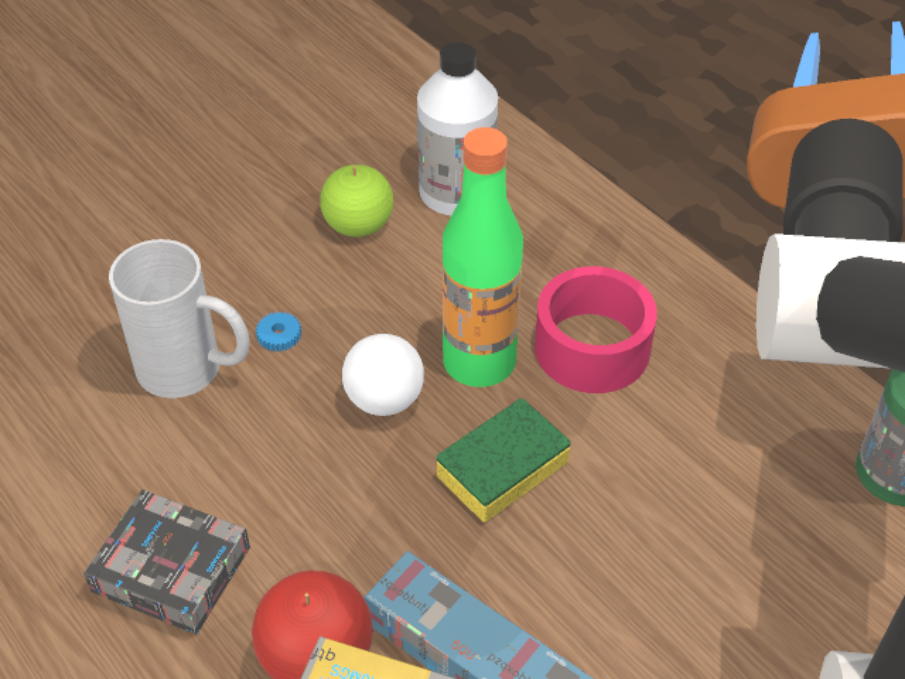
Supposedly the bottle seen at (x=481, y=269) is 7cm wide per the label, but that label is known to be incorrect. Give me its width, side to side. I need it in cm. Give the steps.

Depth ≈ 96.8 cm
Opposite edges: (443, 257), (521, 257)
Span in pixels = 521 − 443 = 78 px
Focal length ≈ 1320 px
Real span = depth × span in pixels / focal length = 96.8 × 78 / 1320 = 5.7 cm
